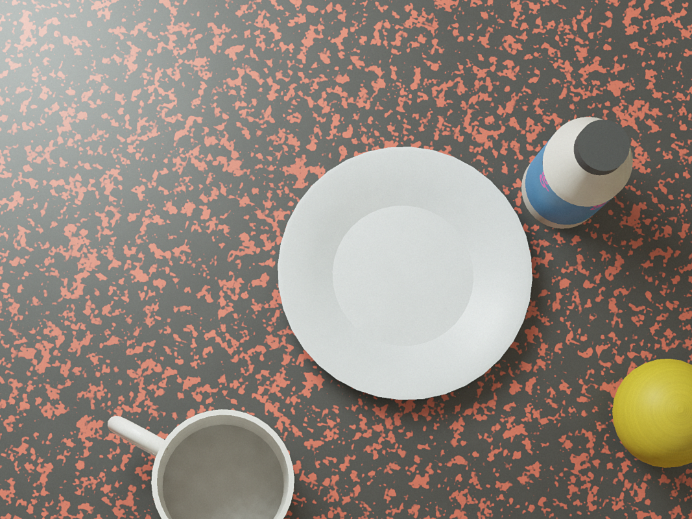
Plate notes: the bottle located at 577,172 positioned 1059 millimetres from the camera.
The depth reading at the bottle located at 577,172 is 1059 millimetres.
